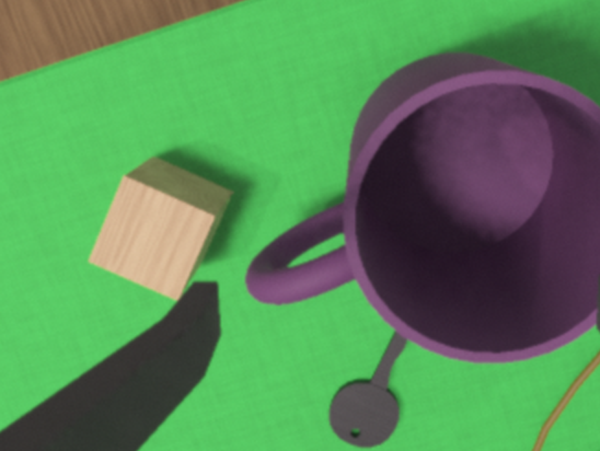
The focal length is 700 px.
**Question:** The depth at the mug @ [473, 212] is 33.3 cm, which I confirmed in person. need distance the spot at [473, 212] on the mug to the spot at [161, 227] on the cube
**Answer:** The spot at [473, 212] on the mug and the spot at [161, 227] on the cube are 14.4 cm apart.

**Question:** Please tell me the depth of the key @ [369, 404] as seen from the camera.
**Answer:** The key @ [369, 404] is at a depth of 36.7 cm.

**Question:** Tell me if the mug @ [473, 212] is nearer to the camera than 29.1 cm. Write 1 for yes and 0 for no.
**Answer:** 0

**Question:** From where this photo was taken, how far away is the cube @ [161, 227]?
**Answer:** The cube @ [161, 227] has a depth from the camera of 31 cm.

